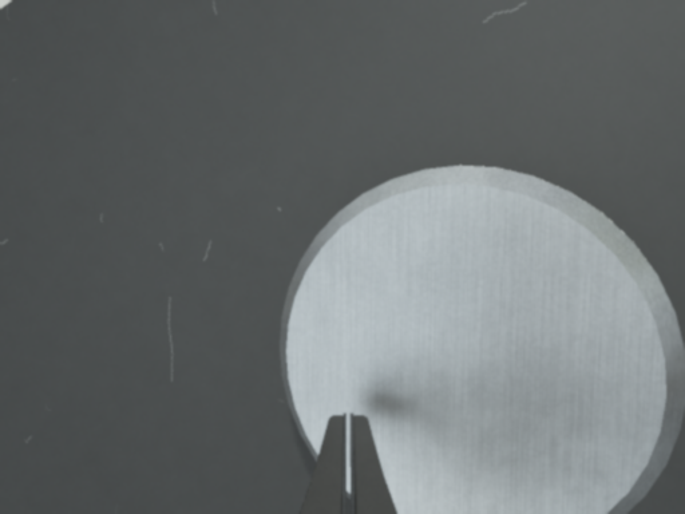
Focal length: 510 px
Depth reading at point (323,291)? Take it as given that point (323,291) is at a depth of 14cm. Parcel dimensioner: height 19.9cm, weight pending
14cm
